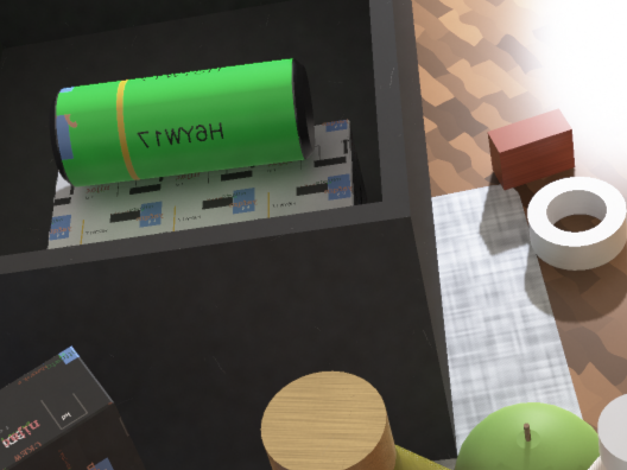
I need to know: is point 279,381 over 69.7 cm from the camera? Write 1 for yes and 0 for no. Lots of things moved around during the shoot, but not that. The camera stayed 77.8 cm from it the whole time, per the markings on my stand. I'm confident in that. 1
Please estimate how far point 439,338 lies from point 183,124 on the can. roughly 20.6 cm
